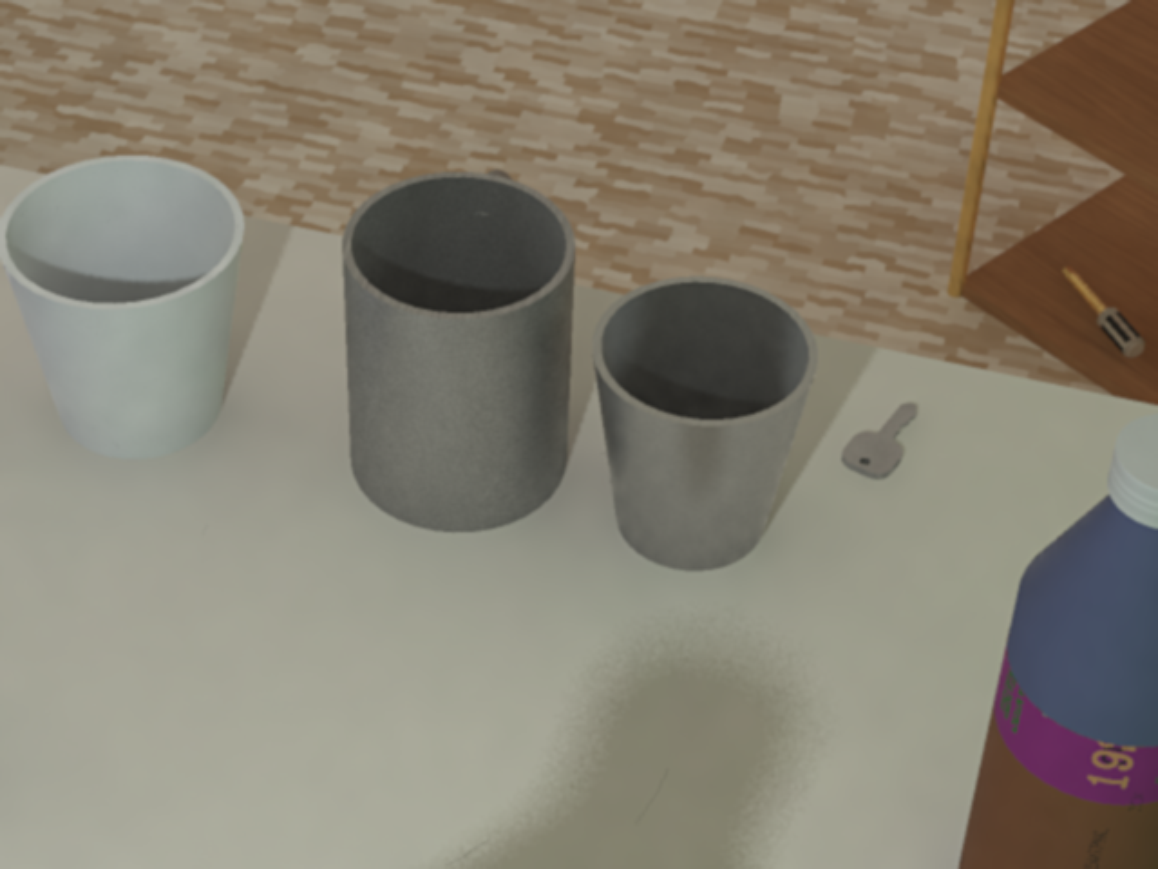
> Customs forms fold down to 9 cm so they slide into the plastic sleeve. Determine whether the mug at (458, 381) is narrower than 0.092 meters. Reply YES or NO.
YES
